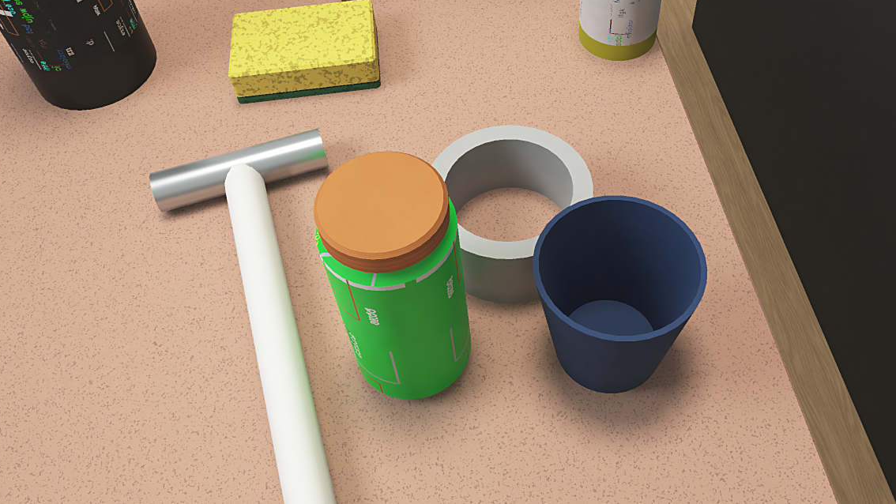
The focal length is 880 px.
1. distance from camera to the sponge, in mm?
roughly 618 mm
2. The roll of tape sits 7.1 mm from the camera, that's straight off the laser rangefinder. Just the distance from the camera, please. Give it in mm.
I think there's been a mix-up: it looks like 559 mm, not 7.1 mm.
